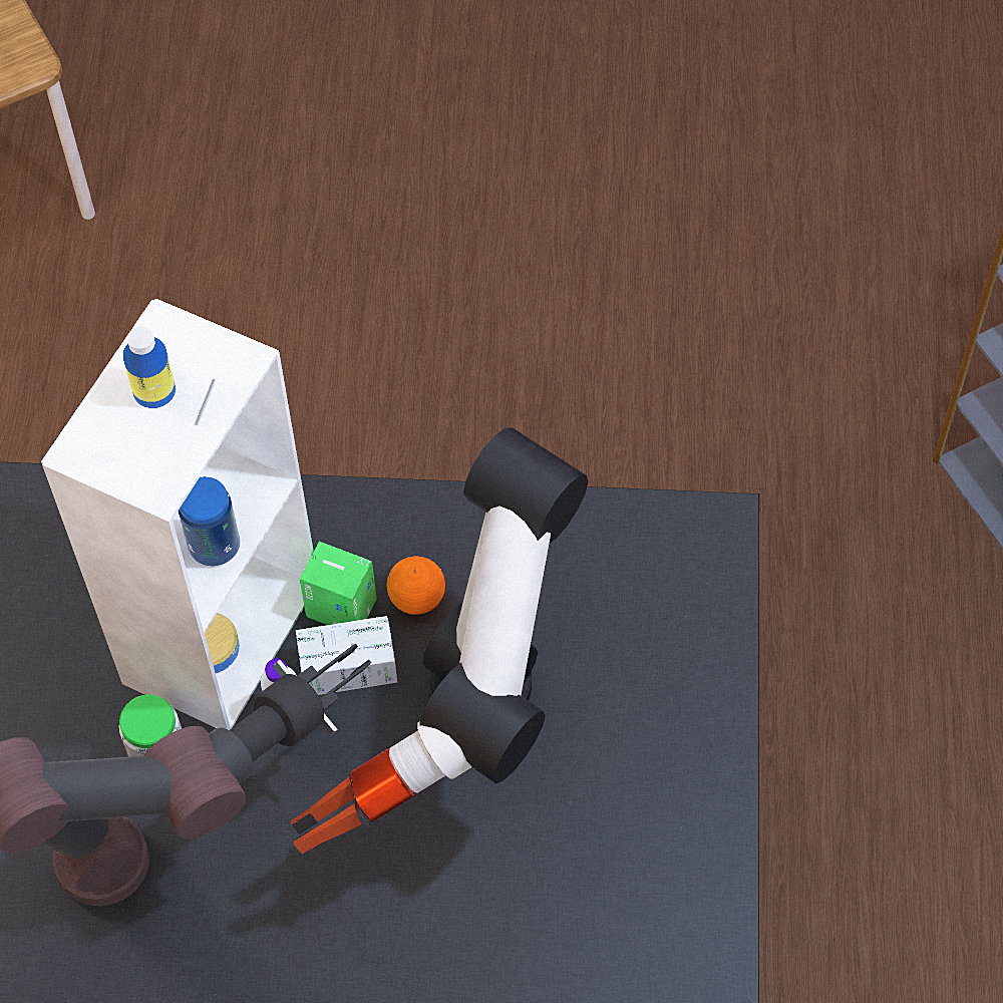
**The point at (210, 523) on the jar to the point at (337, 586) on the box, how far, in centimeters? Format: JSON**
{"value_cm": 34}

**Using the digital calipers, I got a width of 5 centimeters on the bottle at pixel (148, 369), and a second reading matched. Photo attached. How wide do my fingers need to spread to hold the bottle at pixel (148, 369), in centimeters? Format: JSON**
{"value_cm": 5}

